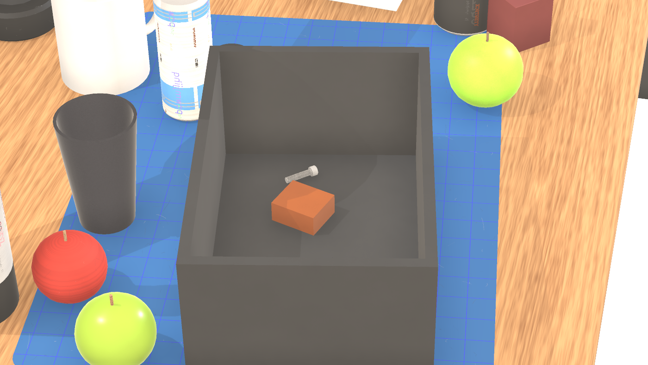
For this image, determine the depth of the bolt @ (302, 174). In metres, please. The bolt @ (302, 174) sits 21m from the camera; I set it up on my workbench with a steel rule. It looks closer to 1.47m, so I'd double-check that 21m.
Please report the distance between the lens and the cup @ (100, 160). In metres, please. About 1.36m.
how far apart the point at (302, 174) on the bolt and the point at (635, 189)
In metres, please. About 1.31m.
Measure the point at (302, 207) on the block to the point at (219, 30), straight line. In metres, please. About 0.34m.
